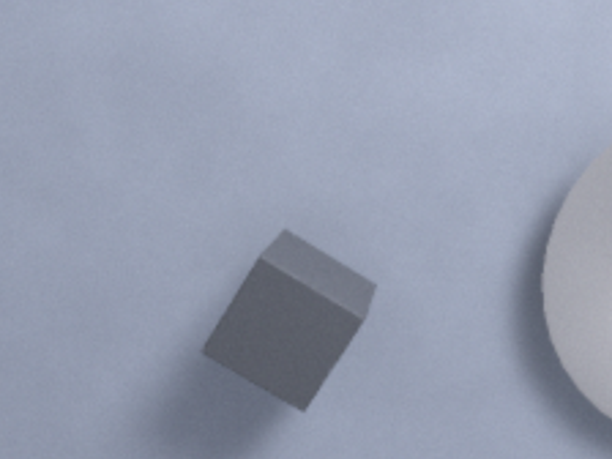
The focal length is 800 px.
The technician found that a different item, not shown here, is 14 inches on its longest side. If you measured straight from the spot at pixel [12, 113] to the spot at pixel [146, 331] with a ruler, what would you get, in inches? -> 4.6 inches.
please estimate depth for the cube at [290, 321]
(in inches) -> 13.4 inches.
